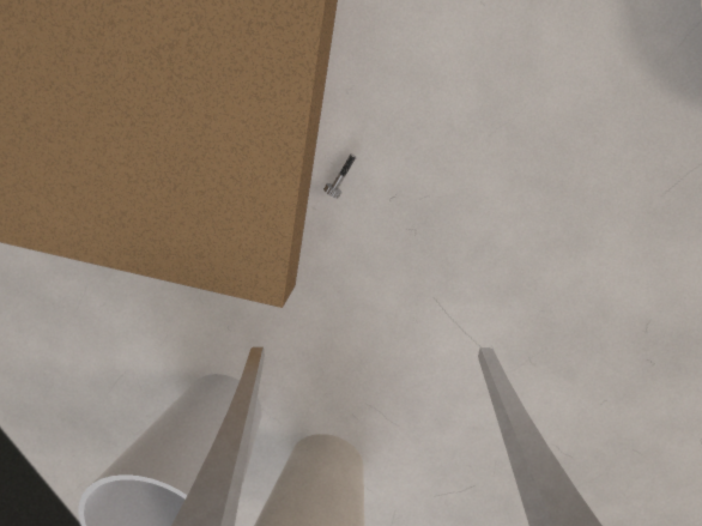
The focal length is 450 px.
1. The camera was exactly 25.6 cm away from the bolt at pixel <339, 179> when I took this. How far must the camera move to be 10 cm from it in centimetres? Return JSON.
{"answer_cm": 15.6}
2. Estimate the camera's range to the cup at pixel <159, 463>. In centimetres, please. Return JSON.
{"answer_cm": 23.8}
